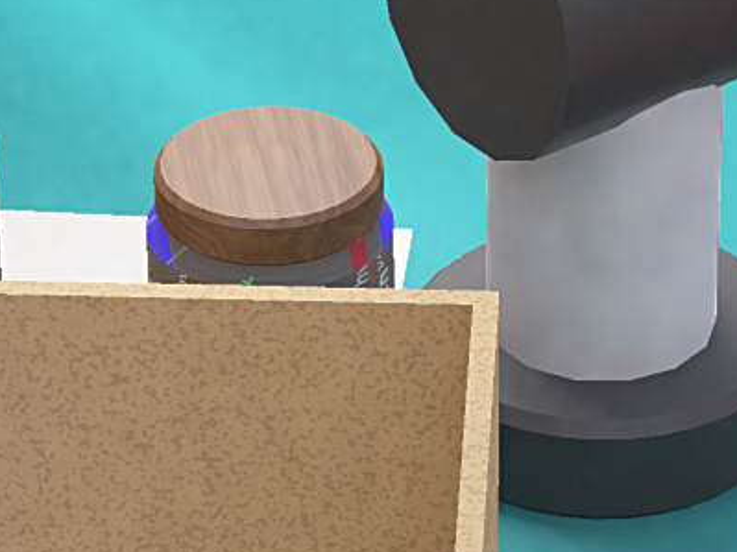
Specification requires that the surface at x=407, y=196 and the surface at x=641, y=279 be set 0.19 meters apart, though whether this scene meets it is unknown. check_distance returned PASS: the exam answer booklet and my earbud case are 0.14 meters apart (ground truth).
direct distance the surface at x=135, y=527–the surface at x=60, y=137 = 0.38 meters
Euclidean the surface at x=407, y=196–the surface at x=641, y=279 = 0.18 meters
